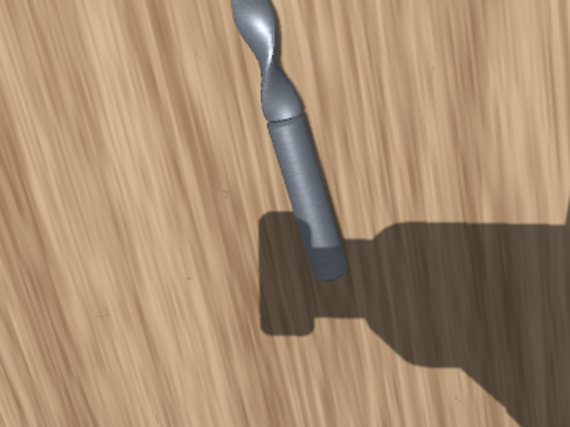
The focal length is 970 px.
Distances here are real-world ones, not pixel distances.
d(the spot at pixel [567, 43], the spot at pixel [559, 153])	35 millimeters
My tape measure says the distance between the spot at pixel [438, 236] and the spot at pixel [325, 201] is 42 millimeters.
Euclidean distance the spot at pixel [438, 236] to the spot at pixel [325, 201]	42 millimeters
